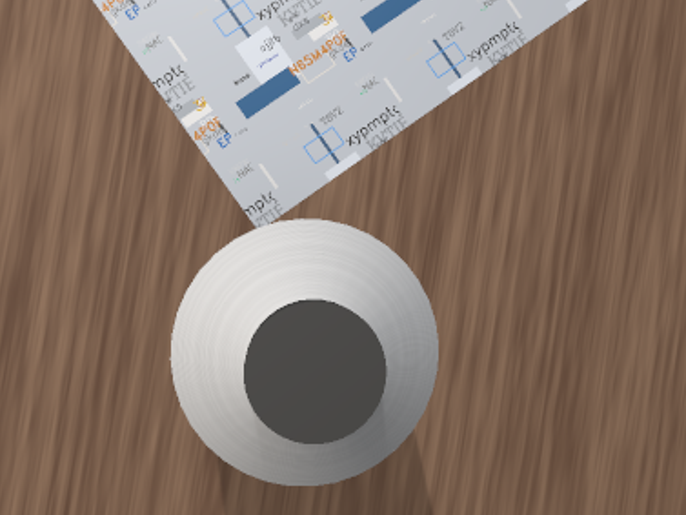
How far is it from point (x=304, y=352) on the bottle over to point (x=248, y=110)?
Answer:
17.6 centimeters
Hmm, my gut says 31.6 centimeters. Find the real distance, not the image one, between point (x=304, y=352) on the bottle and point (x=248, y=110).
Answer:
17.6 centimeters
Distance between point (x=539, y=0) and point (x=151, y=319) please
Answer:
18.9 centimeters
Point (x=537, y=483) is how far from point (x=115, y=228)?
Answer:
18.4 centimeters
